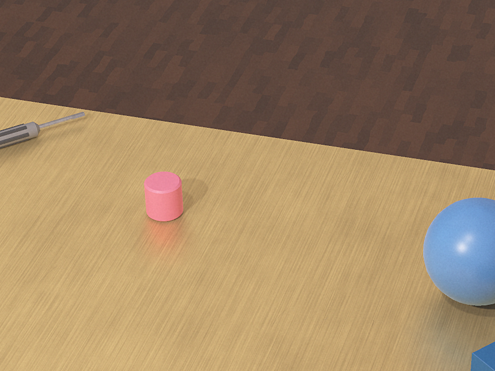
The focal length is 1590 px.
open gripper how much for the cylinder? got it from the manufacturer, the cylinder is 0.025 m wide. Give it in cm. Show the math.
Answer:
True size ≈ 2.5 cm (your figure)
There's nothing to calculate: the width is 2.5 cm.
